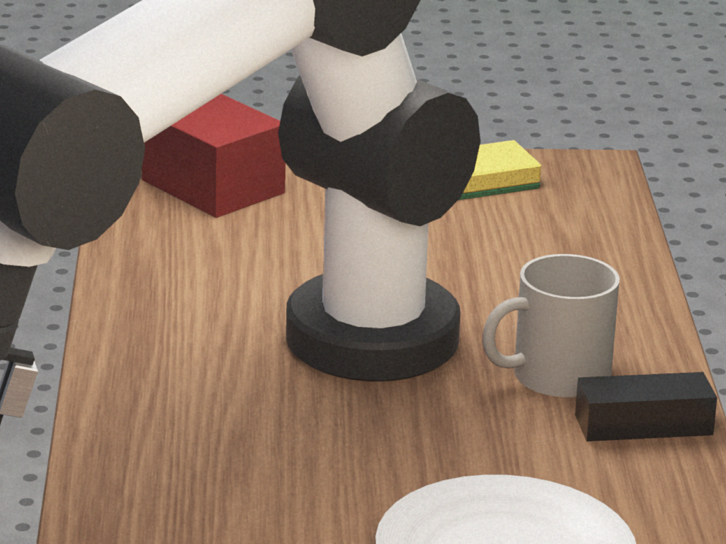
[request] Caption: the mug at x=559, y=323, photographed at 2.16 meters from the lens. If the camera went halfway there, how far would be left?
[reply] 1.08 meters
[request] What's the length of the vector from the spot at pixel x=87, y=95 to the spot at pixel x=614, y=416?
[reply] 0.59 meters
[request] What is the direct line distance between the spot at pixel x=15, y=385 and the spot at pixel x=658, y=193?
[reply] 2.76 meters
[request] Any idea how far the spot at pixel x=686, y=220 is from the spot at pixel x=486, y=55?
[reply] 0.83 meters
